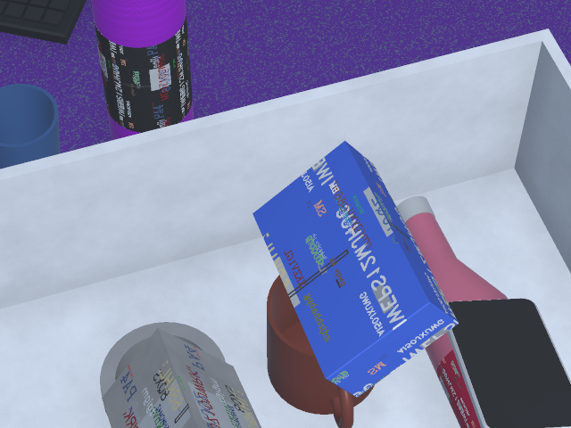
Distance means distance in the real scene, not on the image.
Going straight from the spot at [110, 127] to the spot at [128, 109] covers 0.06 metres.
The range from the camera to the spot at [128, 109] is 1.26 metres.
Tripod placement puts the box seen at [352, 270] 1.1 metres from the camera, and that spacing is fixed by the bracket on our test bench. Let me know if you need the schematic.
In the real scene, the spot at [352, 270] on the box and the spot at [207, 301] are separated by 0.22 metres, point to point.
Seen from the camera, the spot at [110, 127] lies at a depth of 1.38 metres.
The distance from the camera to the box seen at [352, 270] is 1.1 metres.
